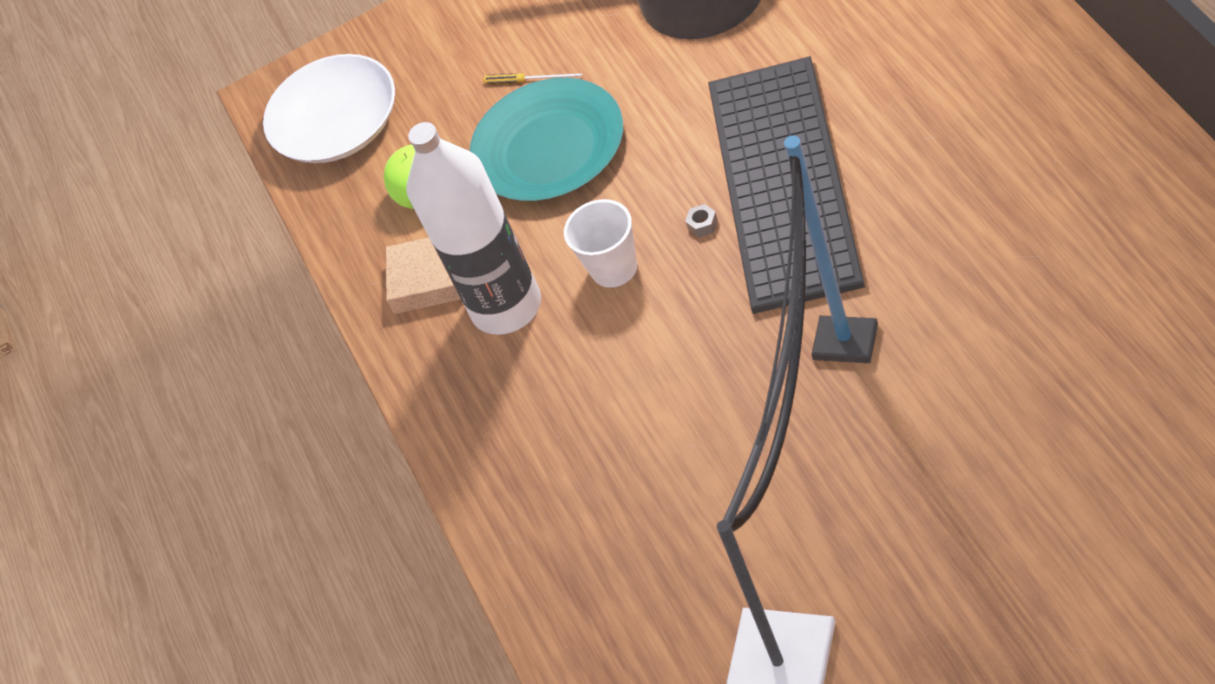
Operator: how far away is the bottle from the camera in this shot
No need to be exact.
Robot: 2.2 meters.
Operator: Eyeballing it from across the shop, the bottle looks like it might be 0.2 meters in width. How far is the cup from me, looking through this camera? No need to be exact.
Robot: 2.4 meters.
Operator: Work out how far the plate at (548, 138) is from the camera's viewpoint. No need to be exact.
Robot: 2.5 meters.
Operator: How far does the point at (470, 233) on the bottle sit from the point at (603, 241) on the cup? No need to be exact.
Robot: 0.2 meters.
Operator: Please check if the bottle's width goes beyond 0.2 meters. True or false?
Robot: False.
